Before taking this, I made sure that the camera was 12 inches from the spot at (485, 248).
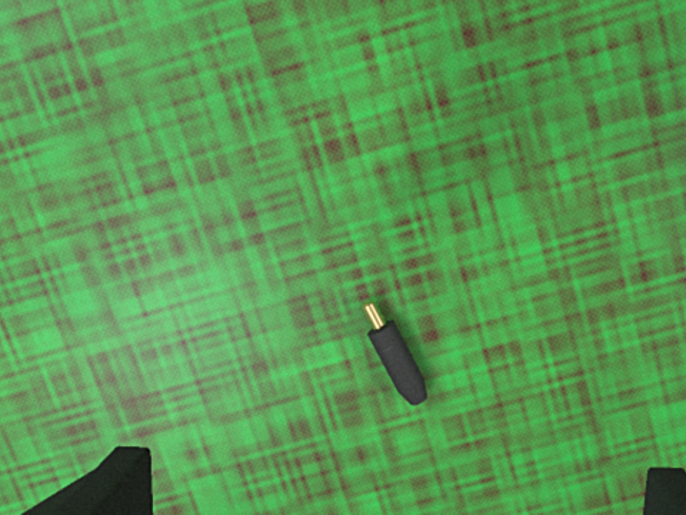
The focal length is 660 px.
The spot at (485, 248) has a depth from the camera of 12 inches.
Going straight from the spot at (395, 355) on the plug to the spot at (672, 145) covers 6.2 inches.
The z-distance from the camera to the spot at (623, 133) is 11.4 inches.
